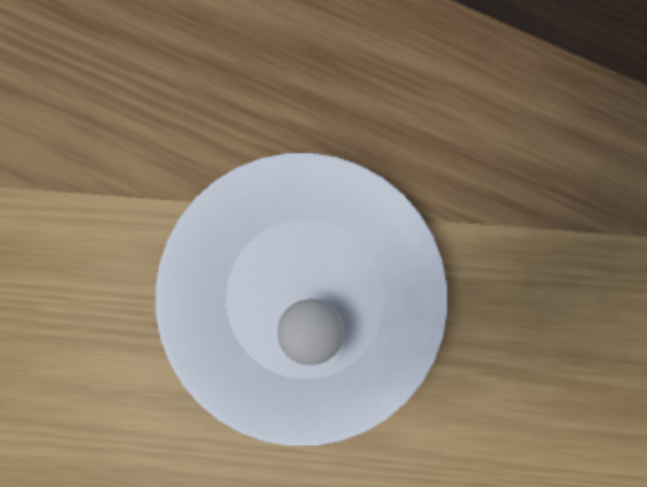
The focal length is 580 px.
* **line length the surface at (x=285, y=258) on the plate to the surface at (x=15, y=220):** 7 in
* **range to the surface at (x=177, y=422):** 15.1 in
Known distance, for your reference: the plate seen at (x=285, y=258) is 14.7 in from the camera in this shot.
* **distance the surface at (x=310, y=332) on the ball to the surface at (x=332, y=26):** 7.7 in
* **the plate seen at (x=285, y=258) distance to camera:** 14.7 in
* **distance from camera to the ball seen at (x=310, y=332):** 12.9 in
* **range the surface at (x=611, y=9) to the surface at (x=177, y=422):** 50.7 in
